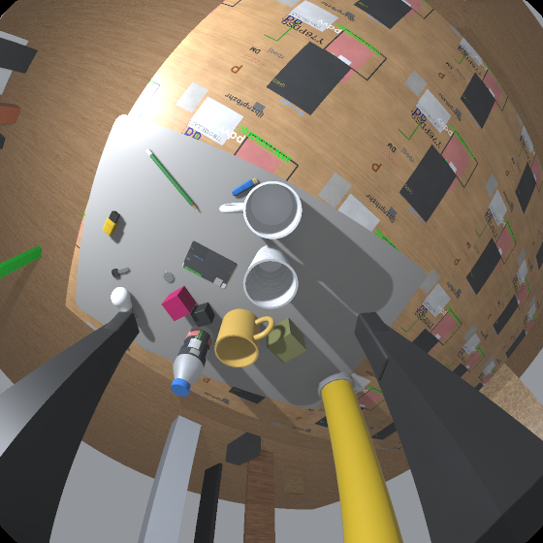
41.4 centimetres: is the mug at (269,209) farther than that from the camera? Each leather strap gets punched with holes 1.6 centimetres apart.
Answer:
no
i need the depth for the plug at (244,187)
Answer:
33.9 centimetres
